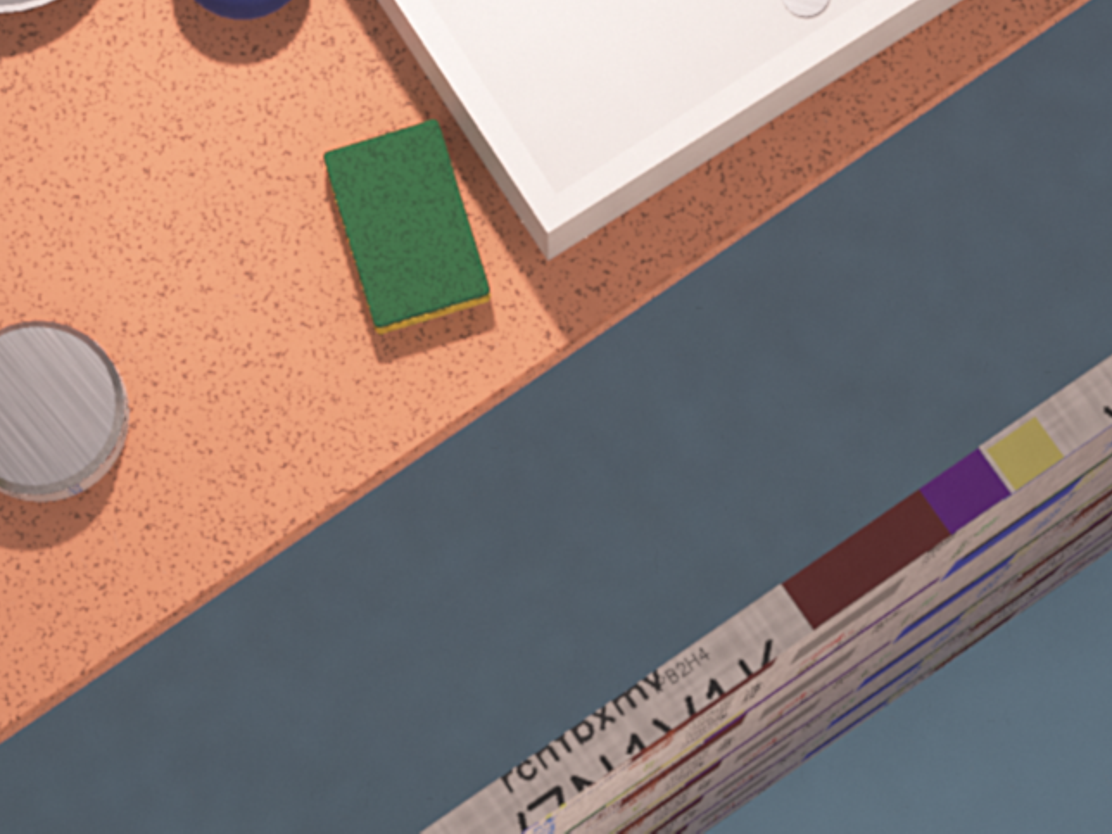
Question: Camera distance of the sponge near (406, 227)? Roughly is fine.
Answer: 2.2 m

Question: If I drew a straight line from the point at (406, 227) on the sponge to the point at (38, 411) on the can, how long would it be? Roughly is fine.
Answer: 0.2 m

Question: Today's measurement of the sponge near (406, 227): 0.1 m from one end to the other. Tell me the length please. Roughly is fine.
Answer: 0.1 m

